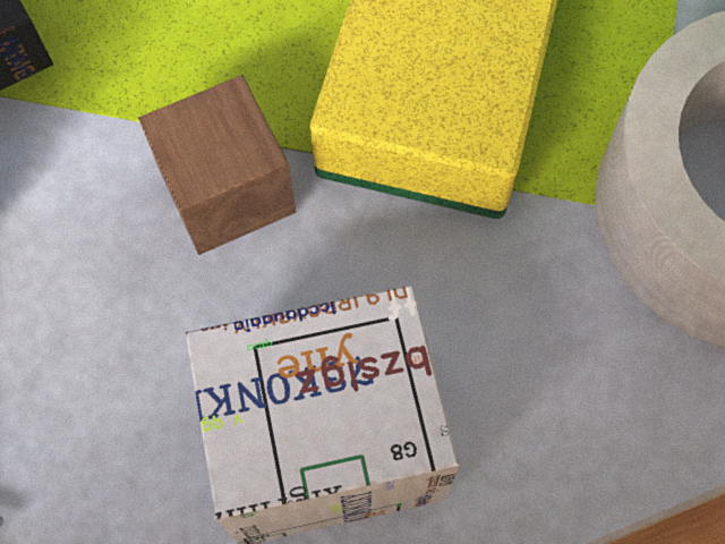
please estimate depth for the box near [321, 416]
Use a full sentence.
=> The box near [321, 416] sits 0.295 m from the camera.
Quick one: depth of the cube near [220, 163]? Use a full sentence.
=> Measured from the camera, the cube near [220, 163] is 0.348 m away.
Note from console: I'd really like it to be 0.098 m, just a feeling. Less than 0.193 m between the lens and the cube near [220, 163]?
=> no
